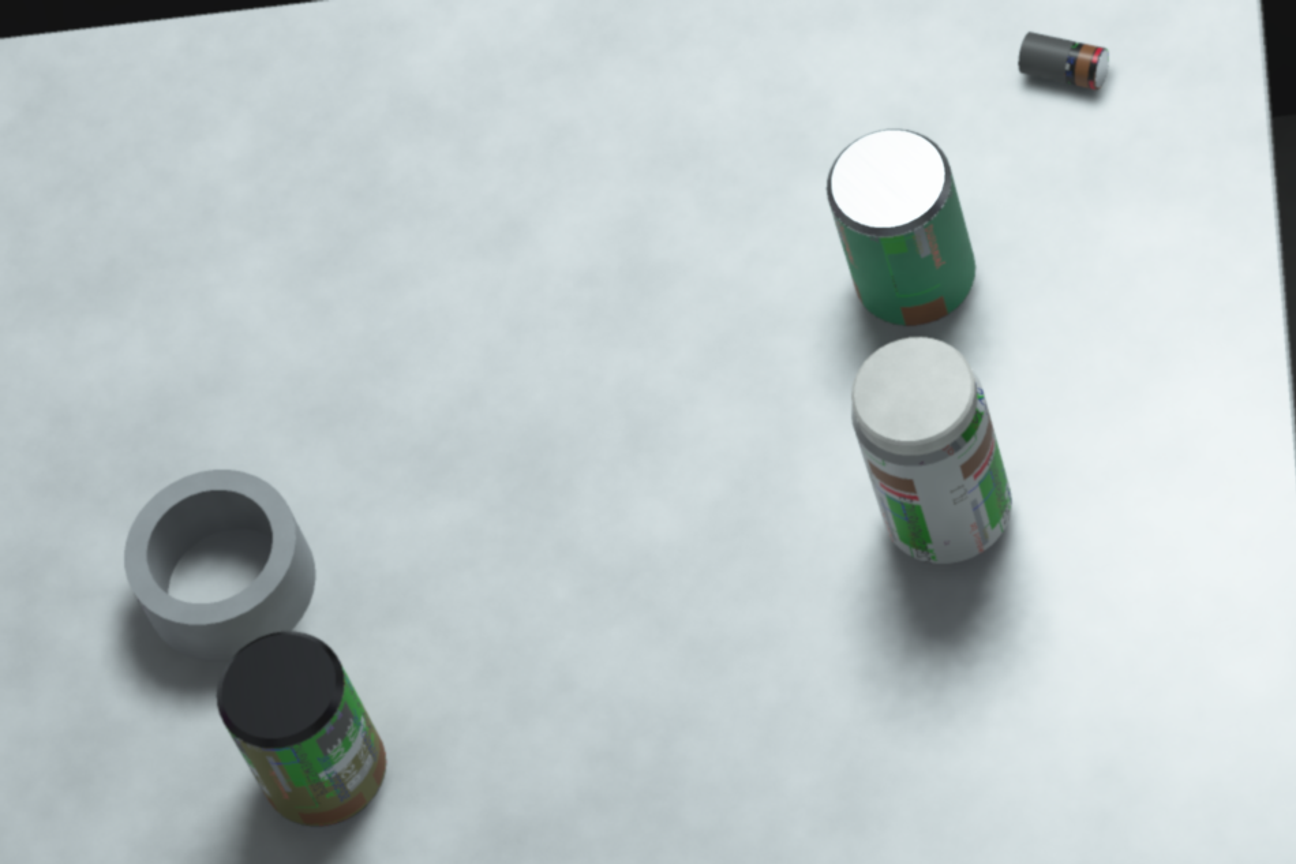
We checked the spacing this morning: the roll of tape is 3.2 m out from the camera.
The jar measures 0.07 m across.
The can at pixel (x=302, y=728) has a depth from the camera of 3.02 m.
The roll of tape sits 3.2 m from the camera.
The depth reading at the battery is 3.26 m.
